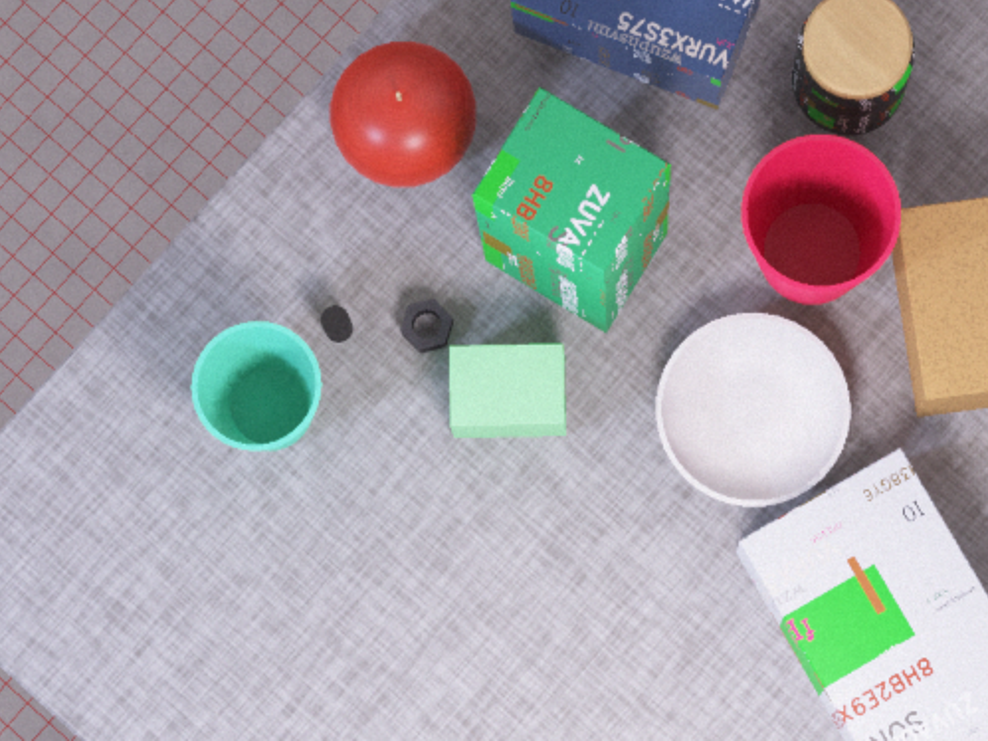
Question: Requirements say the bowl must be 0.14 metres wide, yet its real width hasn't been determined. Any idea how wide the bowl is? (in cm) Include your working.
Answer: Depth ~ 207.0 cm
Edge pixels: (656, 410), (848, 410)
Span in pixels = 848 - 656 = 192 px
Focal length ~ 3800 px
Physical span = depth * span in pixels / focal length = 207.0 * 192 / 3800 = 10.5 cm
